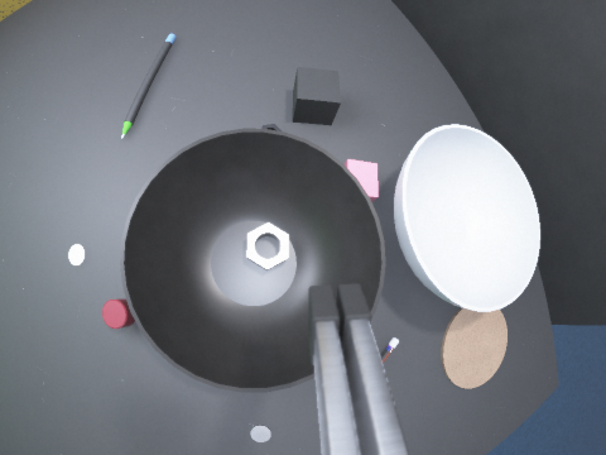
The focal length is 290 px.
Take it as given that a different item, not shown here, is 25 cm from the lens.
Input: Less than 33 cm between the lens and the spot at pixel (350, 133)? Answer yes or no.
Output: Yes
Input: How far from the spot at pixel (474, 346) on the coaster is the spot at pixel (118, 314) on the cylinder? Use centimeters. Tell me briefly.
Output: I get 33.4 cm.
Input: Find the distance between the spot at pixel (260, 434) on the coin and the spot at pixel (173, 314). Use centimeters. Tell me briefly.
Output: The distance is about 13.1 cm.
